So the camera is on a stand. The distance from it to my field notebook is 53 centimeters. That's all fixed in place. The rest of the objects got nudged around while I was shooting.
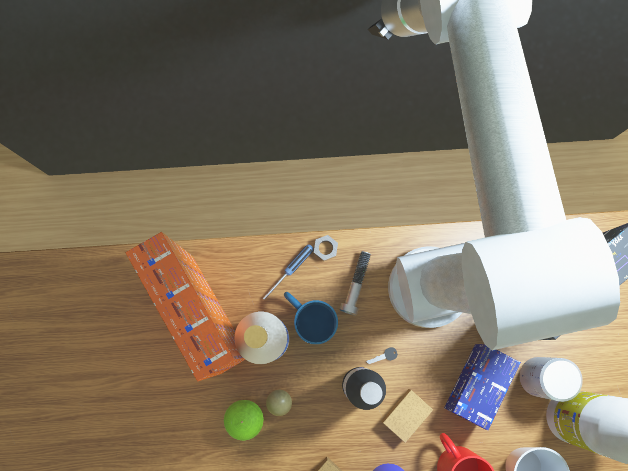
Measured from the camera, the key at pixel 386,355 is 129.5 centimeters away.
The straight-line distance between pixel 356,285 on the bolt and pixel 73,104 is 79.3 centimeters.
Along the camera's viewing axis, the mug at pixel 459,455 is 118 centimeters out.
